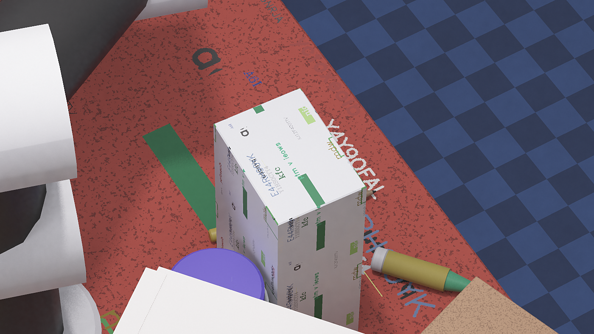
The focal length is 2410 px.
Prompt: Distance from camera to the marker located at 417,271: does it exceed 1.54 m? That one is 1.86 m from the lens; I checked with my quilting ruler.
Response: Yes.

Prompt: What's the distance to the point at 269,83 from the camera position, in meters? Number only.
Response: 1.99

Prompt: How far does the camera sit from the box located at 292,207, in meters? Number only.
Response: 1.68

